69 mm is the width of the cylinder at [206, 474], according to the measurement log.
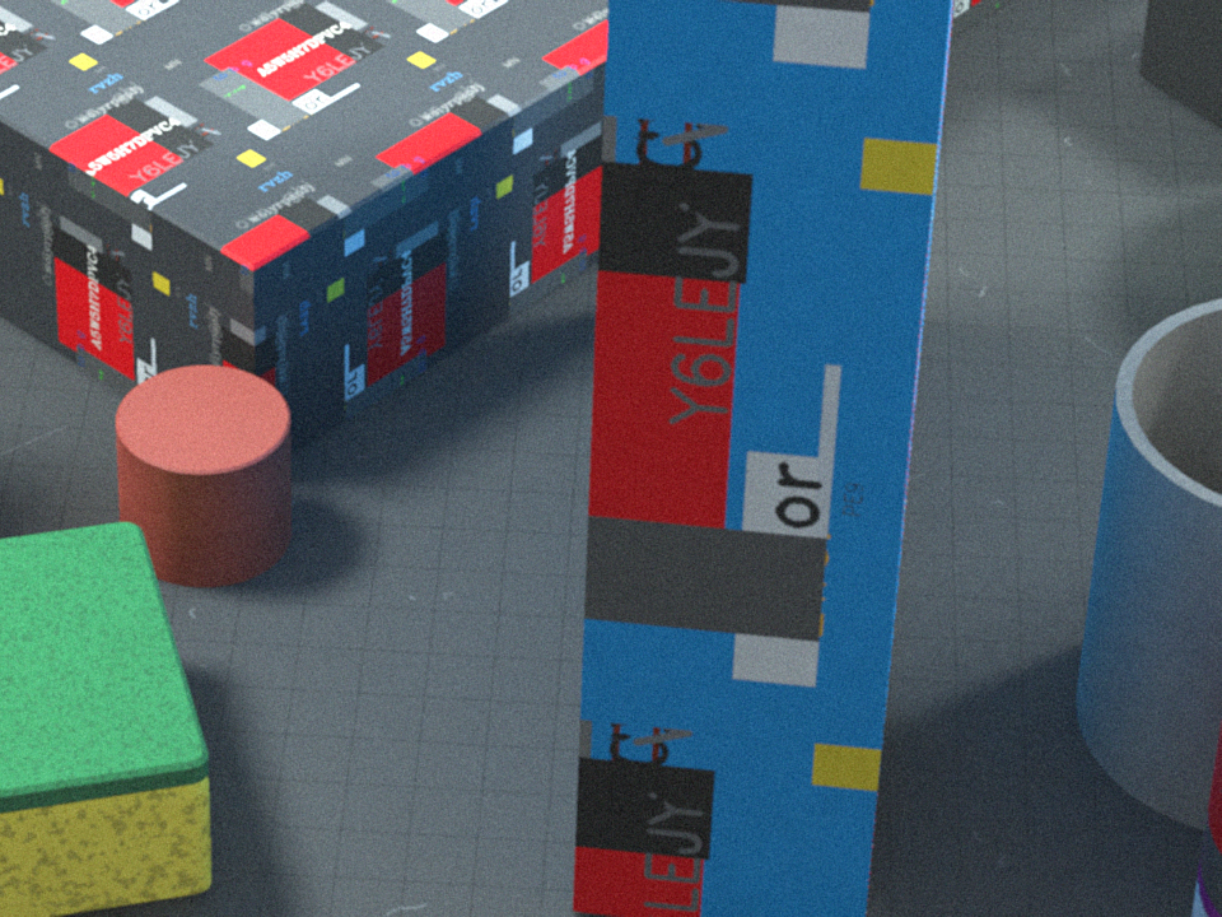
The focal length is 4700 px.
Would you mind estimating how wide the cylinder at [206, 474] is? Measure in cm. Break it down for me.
Physical size = 6.9 cm (from the question)
So the width is 6.9 cm.
